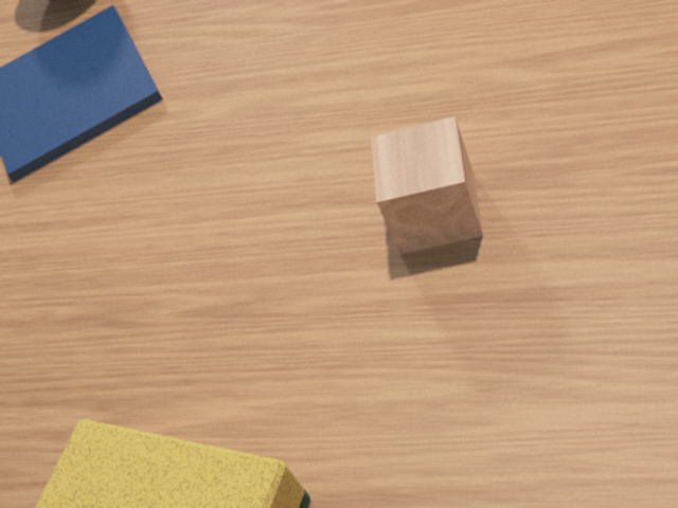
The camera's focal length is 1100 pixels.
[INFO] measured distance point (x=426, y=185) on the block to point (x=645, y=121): 10.4 cm
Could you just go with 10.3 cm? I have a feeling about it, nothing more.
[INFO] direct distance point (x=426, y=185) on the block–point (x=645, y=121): 10.4 cm
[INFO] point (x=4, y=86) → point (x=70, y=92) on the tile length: 4.7 cm
